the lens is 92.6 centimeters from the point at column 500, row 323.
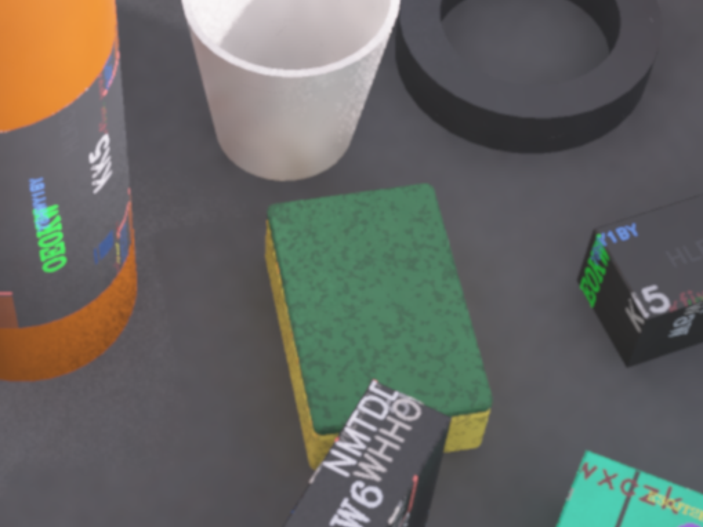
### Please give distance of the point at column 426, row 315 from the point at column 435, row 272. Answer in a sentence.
Taking depth into account, the point at column 426, row 315 and the point at column 435, row 272 are 2.7 centimeters apart.

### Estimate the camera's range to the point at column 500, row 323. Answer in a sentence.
The depth of the point at column 500, row 323 is 92.6 centimeters.

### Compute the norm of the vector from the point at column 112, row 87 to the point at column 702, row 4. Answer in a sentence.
A string stretched from the point at column 112, row 87 to the point at column 702, row 4 would measure 44.1 centimeters.

